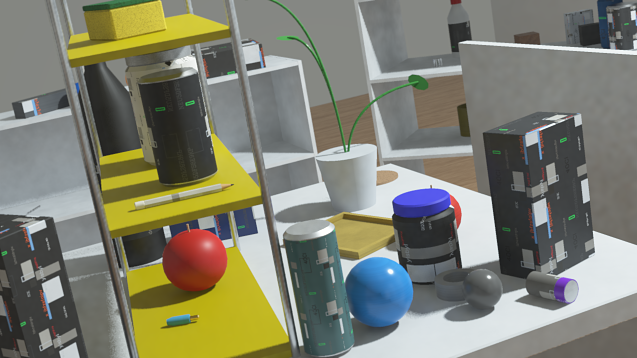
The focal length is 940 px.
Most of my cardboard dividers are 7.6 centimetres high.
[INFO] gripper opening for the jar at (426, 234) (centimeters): 7.1
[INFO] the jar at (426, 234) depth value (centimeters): 108.1
